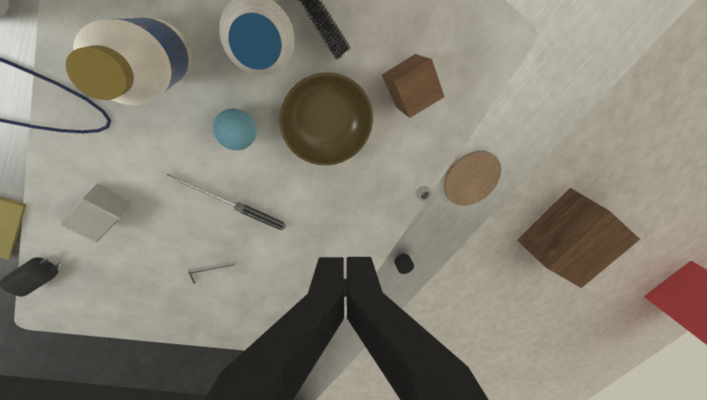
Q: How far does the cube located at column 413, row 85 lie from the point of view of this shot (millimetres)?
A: 315 mm
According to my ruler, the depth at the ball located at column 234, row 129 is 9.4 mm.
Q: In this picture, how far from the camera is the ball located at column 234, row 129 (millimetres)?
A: Roughly 299 mm. The 9.4 mm figure must have the wrong number or unit.
